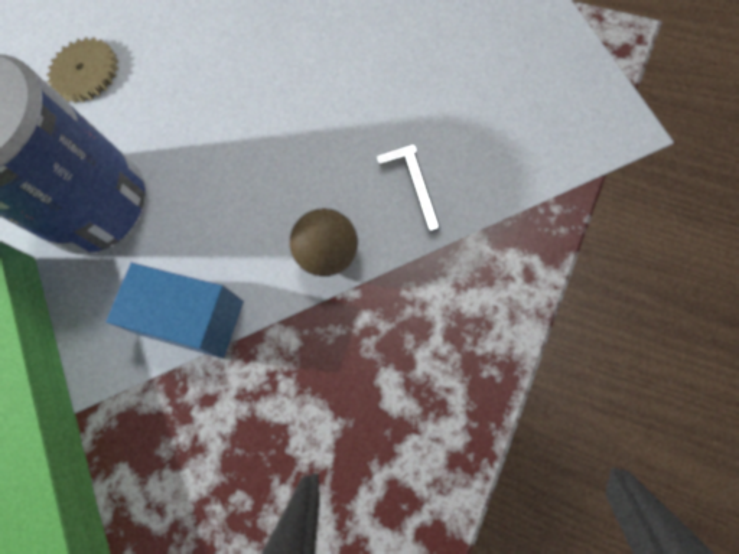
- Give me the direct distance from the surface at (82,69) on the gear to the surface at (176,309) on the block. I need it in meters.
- 0.218 m
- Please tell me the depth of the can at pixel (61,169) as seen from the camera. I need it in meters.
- 0.303 m
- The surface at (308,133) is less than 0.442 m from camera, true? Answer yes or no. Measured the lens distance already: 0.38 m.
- yes
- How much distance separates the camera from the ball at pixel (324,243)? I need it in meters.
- 0.313 m
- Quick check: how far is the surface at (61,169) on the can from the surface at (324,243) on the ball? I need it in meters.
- 0.142 m
